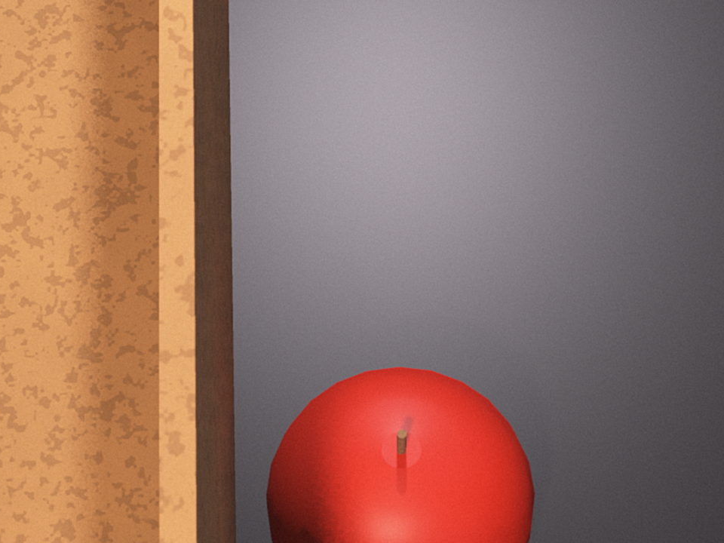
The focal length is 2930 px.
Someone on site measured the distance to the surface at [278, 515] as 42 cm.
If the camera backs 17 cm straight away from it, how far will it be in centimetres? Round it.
59 cm

